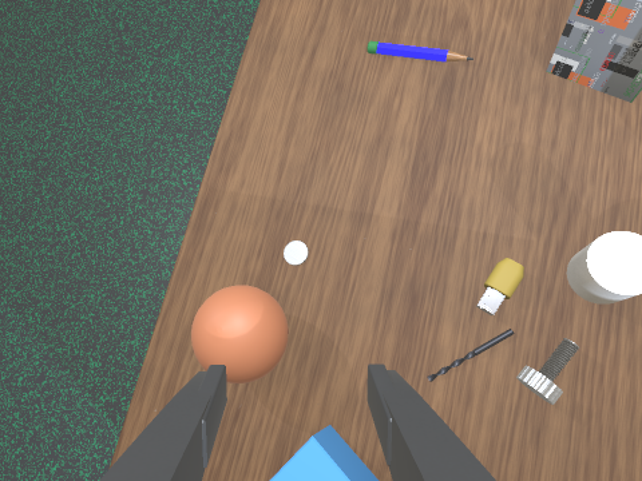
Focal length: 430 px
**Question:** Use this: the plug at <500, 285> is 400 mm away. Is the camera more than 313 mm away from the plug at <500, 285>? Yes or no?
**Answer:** Yes.

